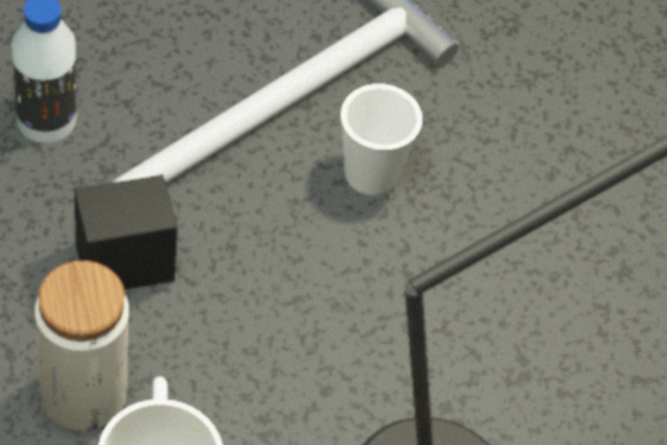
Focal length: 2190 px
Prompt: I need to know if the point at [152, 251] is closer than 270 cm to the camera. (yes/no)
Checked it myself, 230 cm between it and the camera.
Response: Yes.

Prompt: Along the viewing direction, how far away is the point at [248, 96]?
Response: ~251 cm.

